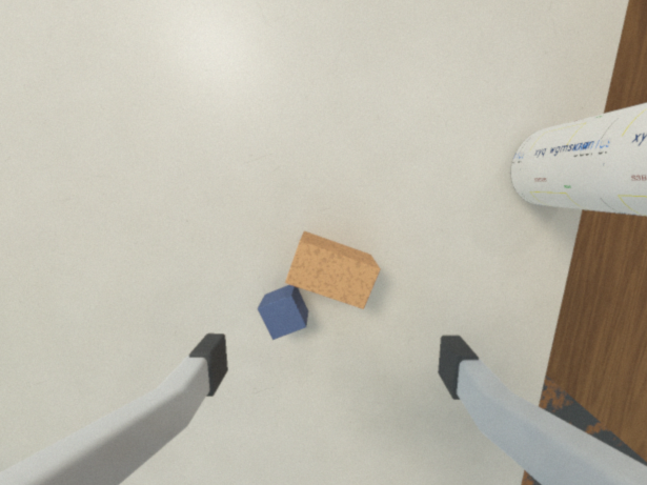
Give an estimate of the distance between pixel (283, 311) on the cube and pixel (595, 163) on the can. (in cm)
23.7 cm.
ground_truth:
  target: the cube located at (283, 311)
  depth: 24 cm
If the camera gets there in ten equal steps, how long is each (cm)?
2.4 cm.
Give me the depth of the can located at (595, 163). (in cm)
16.5 cm.
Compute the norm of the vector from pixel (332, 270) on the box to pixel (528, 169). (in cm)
17.6 cm.
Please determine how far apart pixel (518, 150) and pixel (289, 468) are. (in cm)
39.8 cm.
